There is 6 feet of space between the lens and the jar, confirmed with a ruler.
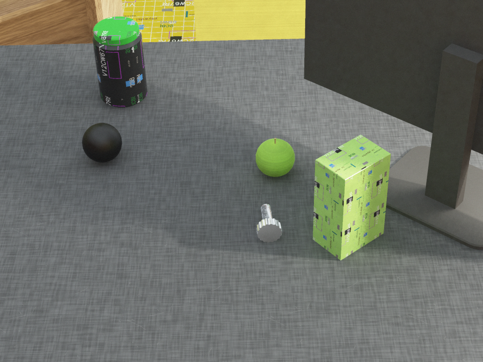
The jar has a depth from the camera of 6 feet.
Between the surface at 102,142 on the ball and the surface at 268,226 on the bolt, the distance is 1 foot.
